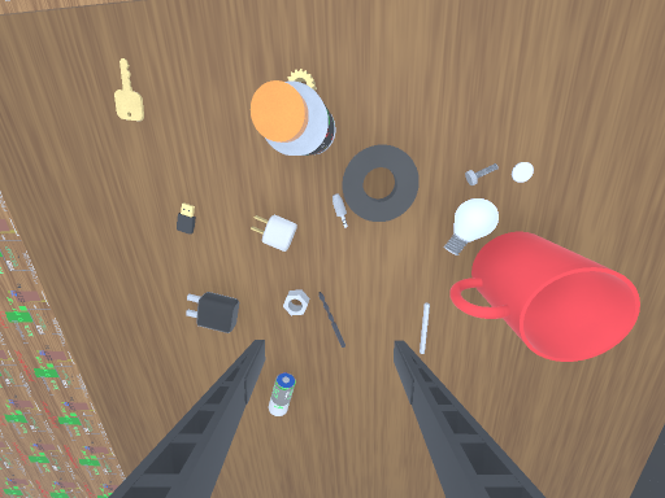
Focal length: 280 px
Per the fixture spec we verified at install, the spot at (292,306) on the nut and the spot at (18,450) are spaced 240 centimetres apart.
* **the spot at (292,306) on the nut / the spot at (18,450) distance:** 240 centimetres
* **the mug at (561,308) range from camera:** 26.4 centimetres
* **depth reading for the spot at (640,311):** 30 centimetres
